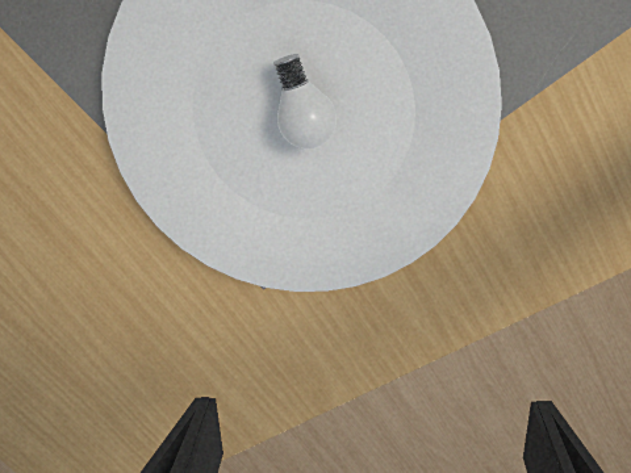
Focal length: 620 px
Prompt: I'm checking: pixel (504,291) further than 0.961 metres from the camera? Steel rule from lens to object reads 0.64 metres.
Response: No

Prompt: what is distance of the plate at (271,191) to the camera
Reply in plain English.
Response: It's 0.593 metres away.

